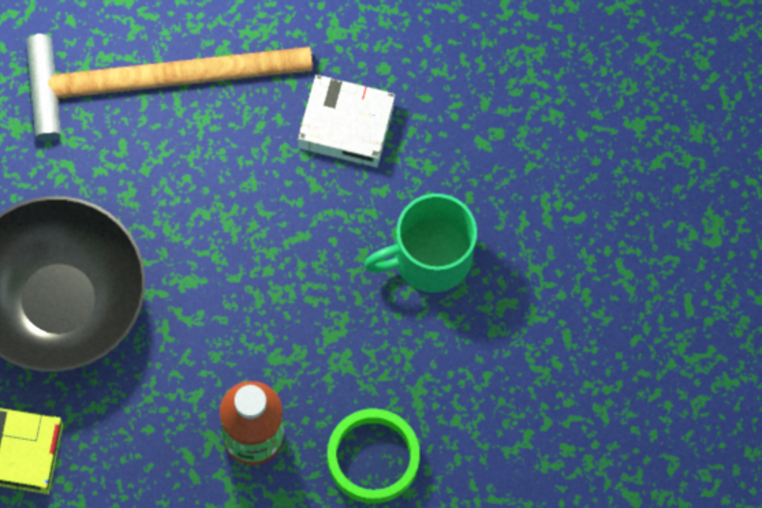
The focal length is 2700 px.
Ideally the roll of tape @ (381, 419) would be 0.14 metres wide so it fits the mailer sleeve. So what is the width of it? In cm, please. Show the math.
Distance from the camera ≈ 272.2 cm
Opposite edges: (328, 456), (418, 456)
Apparent span = 418 - 328 = 90 px
True span = distance from the camera × apparent span / focal length = 272.2 × 90 / 2700 = 9.1 cm
